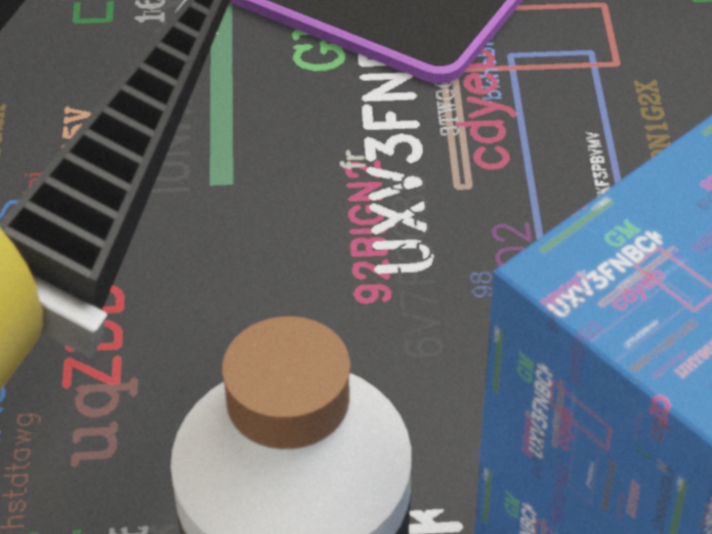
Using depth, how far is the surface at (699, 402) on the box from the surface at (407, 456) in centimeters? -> 11 centimeters
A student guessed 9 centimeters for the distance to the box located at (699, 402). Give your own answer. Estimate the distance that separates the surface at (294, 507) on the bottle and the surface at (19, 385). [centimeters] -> 17 centimeters
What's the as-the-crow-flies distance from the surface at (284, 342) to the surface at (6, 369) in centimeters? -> 7 centimeters
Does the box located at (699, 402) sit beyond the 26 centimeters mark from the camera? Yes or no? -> yes
